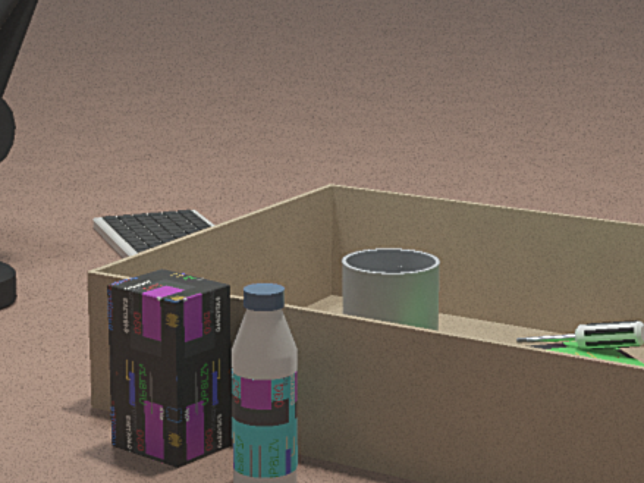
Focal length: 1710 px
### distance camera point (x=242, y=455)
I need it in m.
1.27 meters

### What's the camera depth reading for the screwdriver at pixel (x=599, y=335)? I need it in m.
1.49 meters

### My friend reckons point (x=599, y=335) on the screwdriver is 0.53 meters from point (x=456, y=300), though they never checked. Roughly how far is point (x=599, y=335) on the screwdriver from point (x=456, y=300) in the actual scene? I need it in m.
0.24 meters

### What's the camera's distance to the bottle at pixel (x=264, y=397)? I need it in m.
1.25 meters

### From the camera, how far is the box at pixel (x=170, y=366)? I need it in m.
1.31 meters

